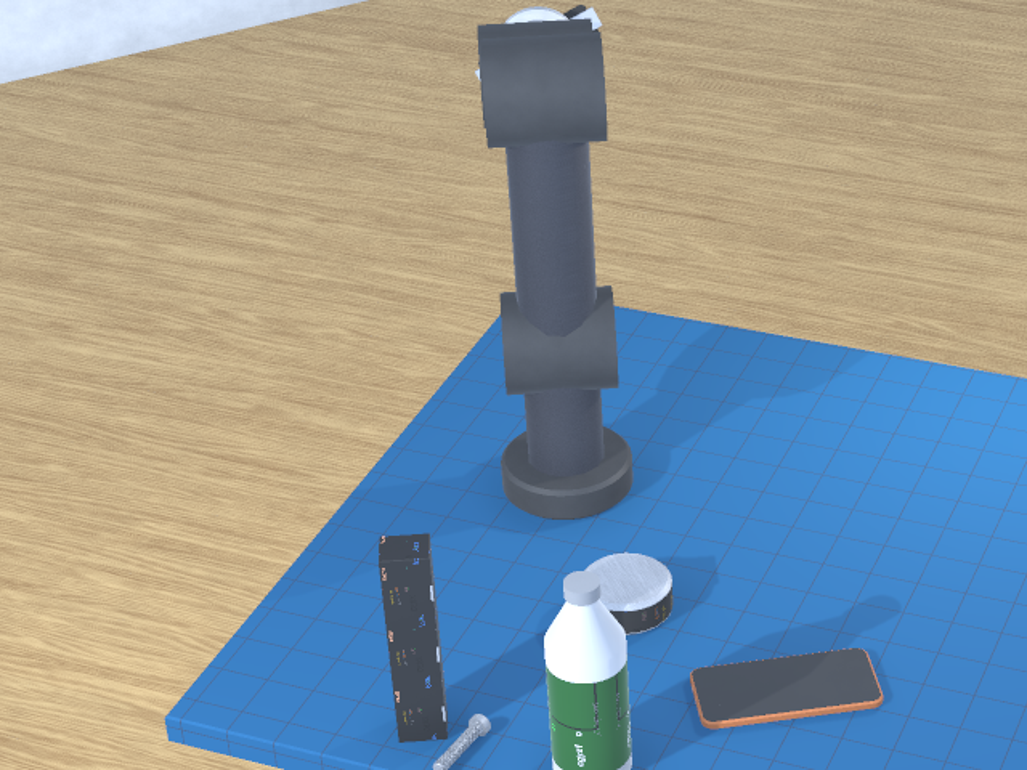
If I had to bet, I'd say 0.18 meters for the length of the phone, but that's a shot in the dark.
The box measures 0.04 meters across.
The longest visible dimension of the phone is 0.16 meters.
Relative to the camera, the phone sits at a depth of 2.21 meters.
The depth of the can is 2.29 meters.
